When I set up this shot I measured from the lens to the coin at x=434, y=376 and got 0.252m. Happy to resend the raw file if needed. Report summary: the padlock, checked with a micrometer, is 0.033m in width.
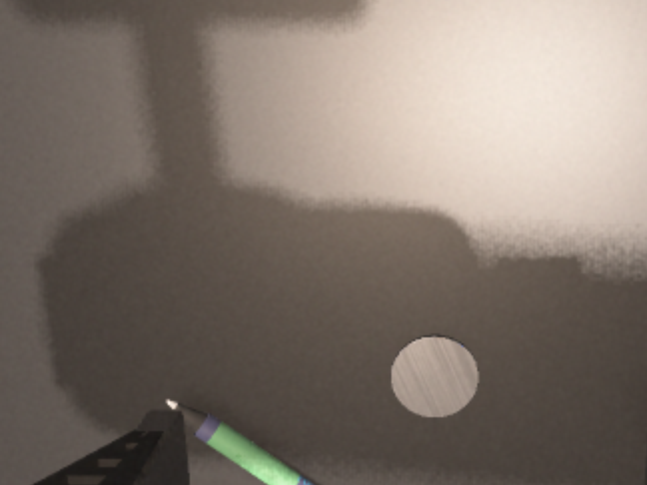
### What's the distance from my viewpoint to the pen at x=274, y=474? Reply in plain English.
The camera depth at the pen at x=274, y=474 is 0.261m.

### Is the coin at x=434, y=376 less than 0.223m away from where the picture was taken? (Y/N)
N

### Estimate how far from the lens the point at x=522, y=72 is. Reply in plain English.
The camera is separated from the point at x=522, y=72 by 0.227m.

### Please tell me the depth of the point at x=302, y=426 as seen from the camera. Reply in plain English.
Along the camera's viewing axis, the point at x=302, y=426 is 0.264m out.

